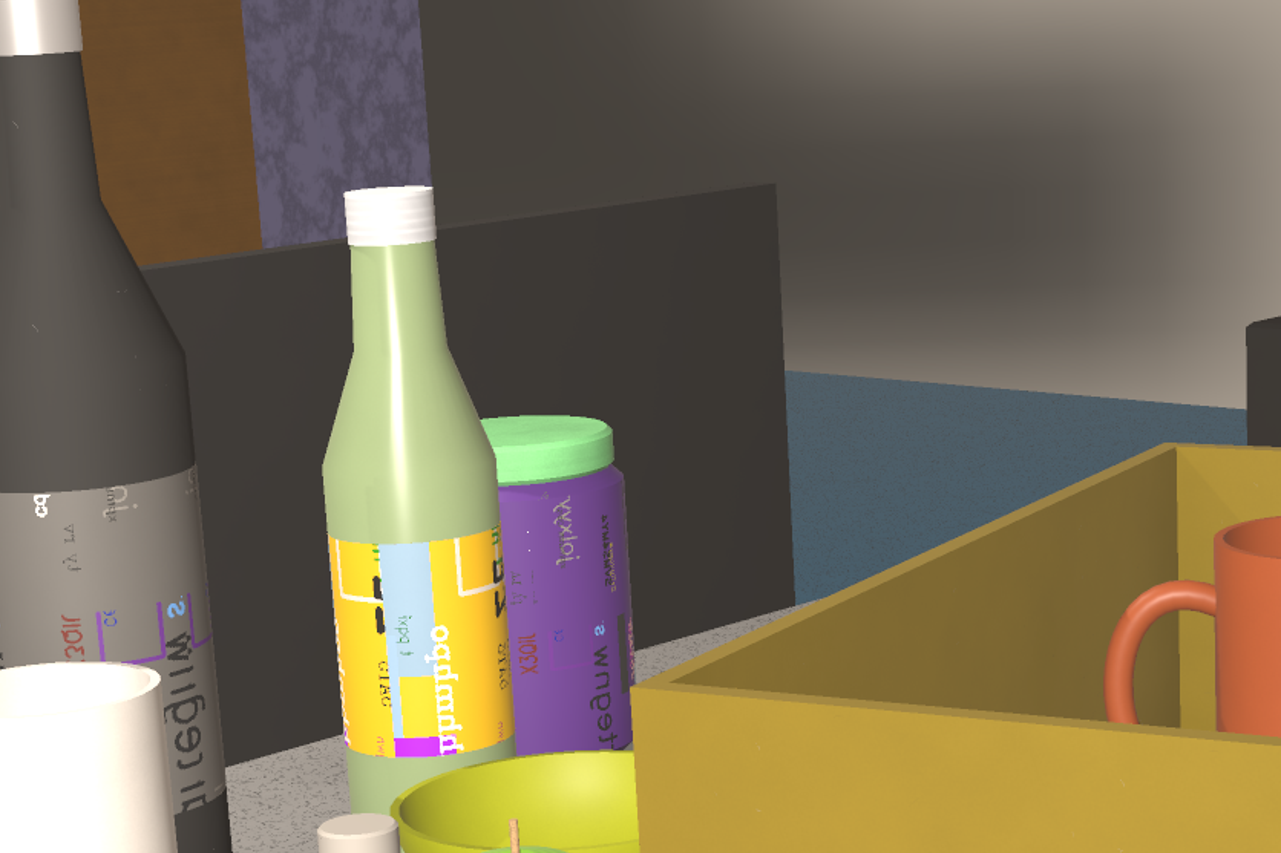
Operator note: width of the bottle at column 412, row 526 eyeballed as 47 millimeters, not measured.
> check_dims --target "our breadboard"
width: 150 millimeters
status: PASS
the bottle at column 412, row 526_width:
59 millimeters
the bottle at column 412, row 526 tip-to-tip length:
200 millimeters
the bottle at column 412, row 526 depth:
1014 millimeters
